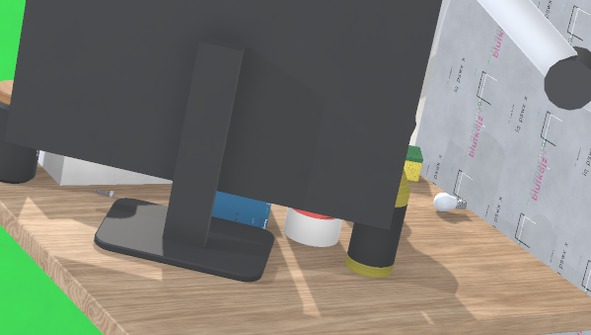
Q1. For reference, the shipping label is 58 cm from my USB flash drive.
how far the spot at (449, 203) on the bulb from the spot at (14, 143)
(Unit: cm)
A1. About 66 cm

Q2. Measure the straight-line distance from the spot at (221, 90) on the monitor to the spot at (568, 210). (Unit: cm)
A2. About 79 cm

